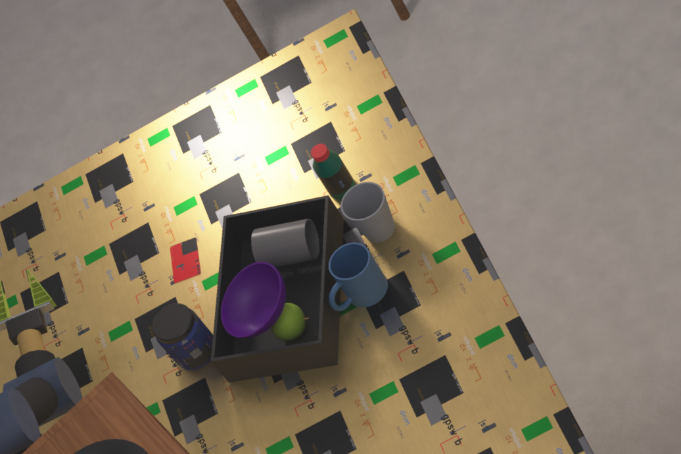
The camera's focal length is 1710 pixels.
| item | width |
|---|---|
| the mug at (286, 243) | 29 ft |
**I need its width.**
I think there's been a mix-up: it looks like 0.2 ft, not 29 ft.

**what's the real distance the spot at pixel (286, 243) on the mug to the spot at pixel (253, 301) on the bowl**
about 0.4 ft

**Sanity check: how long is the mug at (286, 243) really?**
about 0.4 ft

